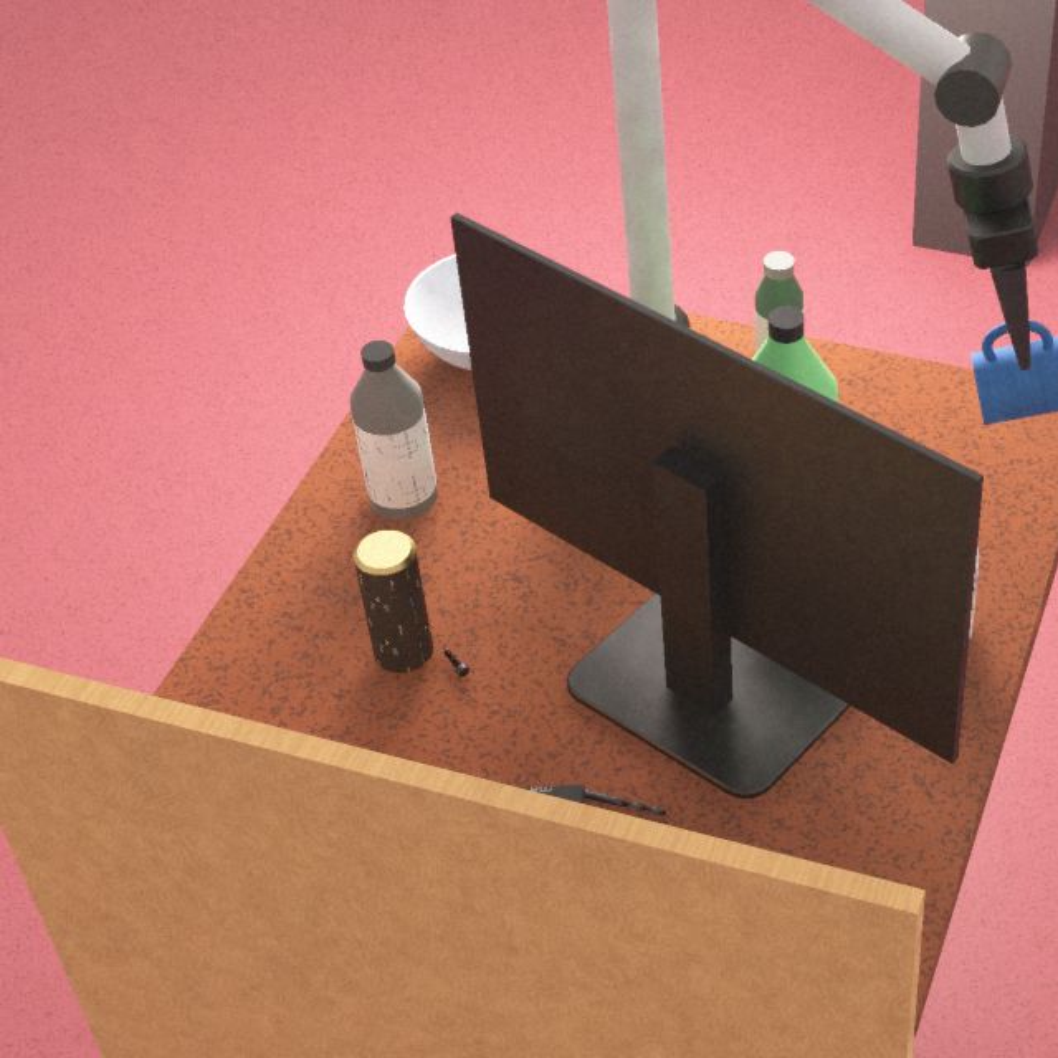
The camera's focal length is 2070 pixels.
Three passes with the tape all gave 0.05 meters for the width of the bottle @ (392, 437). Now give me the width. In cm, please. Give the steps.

Actual size ≈ 5.0 cm (from the question)
So the width is 5.0 cm.
